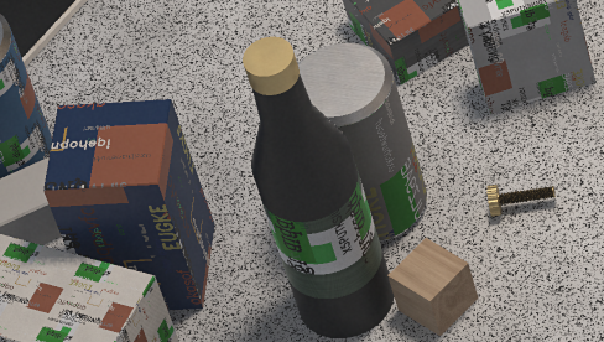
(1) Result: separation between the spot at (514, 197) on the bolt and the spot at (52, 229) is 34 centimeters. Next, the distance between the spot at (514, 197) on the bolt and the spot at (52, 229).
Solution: 34 centimeters
